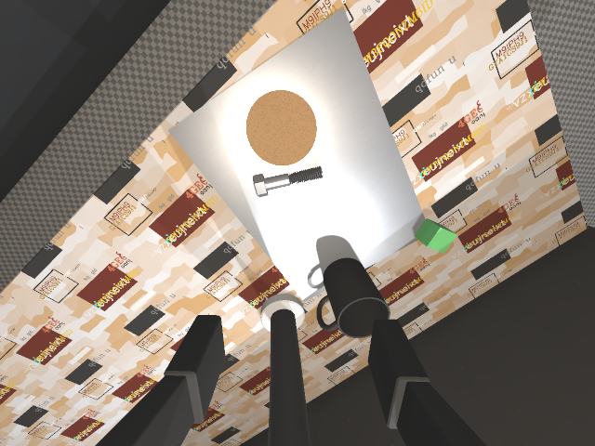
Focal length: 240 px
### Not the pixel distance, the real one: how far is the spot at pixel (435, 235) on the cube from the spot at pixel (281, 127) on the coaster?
They're about 31.6 centimeters apart.

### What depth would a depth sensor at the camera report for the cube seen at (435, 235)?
41.9 centimeters, roughly.

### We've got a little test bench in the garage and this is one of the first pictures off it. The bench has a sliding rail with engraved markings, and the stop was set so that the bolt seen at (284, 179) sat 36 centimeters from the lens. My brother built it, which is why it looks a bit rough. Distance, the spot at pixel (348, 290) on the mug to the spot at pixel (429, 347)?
I get 32.7 centimeters.

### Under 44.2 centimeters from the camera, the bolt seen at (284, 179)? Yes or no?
Yes.

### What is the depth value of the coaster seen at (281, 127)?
34.9 centimeters from the camera.

